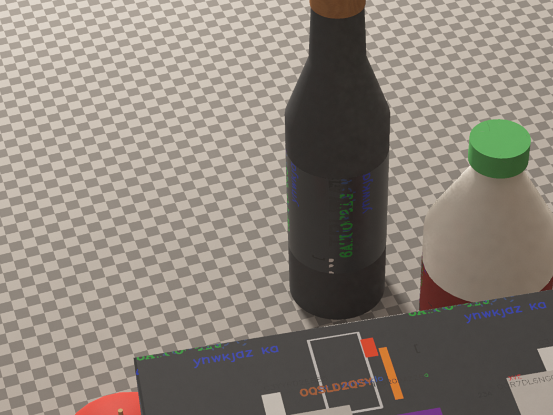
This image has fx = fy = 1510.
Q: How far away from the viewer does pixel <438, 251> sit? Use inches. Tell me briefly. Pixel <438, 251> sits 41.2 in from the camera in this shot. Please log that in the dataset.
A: Along the camera's viewing axis, pixel <438, 251> is 41.2 in out.
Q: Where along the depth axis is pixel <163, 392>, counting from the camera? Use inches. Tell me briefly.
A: The camera sees pixel <163, 392> at a depth of 25.8 in.
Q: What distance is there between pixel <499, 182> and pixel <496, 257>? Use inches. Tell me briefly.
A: Between pixel <499, 182> and pixel <496, 257>, the distance is 2.1 in.
